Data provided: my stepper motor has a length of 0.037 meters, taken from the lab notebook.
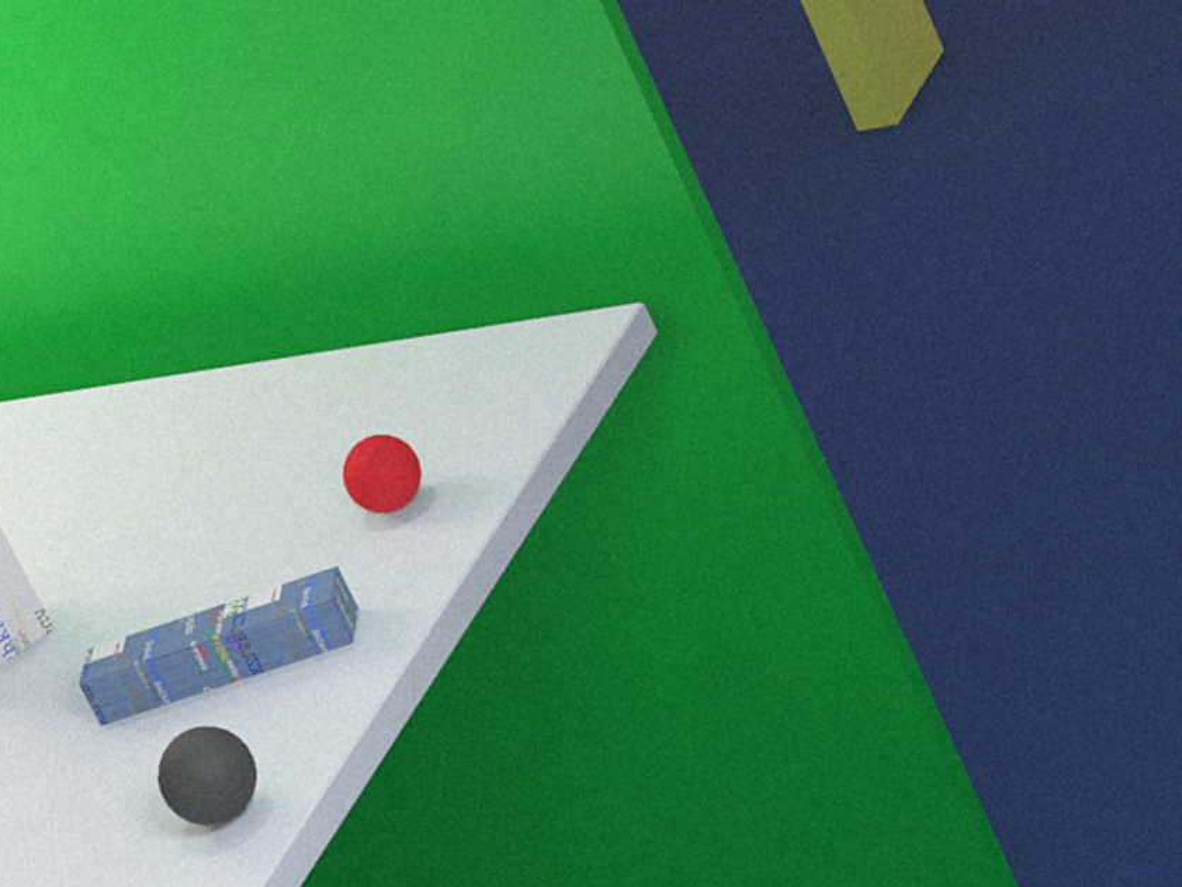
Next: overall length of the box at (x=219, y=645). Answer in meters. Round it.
0.2
